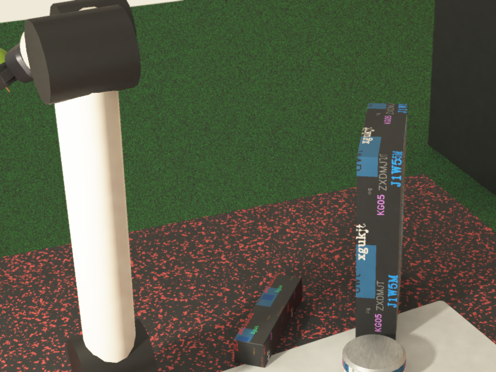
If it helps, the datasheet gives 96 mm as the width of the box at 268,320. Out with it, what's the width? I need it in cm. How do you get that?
Physical span = 9.6 cm (as stated)
So the width is 9.6 cm.
